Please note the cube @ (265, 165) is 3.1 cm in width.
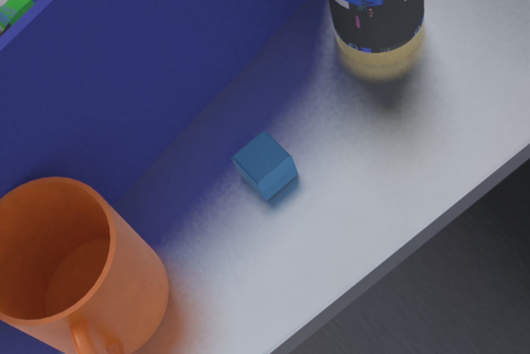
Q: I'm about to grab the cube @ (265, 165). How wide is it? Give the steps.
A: True span ≈ 3.1 cm (as stated)
No estimate is needed, so the answer is 3.1 cm.
